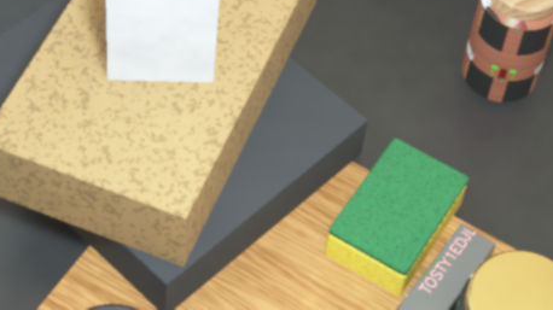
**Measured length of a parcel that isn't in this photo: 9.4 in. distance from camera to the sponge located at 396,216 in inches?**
42

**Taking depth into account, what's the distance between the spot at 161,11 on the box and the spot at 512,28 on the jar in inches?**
11.2

